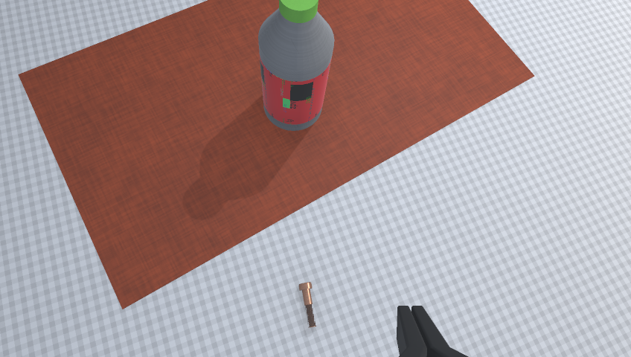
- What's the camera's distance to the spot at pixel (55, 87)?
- 0.43 m
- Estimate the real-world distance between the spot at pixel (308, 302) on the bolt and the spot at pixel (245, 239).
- 0.087 m
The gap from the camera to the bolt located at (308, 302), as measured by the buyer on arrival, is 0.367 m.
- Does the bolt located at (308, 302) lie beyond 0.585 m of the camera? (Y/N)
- N
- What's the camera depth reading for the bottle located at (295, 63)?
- 0.327 m
